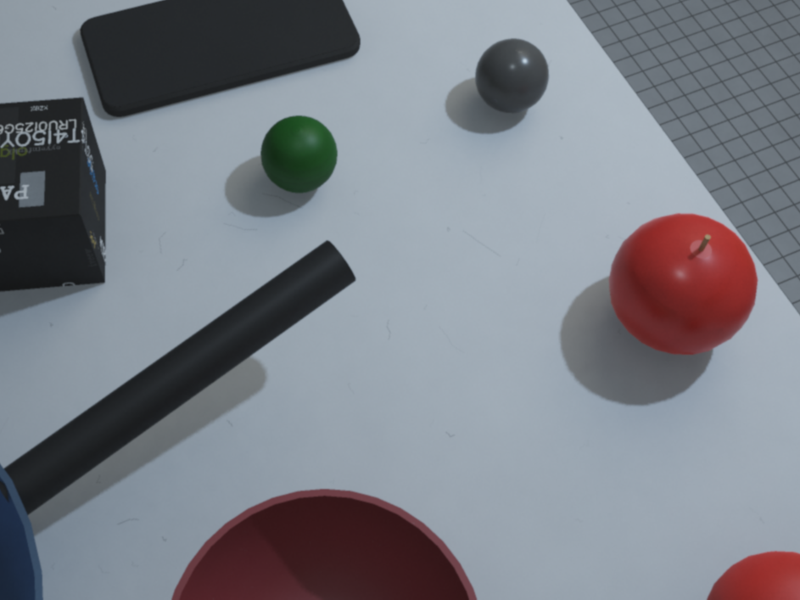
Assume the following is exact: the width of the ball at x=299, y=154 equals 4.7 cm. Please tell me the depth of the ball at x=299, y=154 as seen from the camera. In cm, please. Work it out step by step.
Actual size ~ 4.7 cm (as stated)
Edge pixels: (260, 154), (337, 154)
Size in pixels = 337 - 260 = 77 px
Focal length ~ 1080 px
Depth = focal length * actual size / size in pixels = 1080 * 4.7 / 77 = 65.9 cm
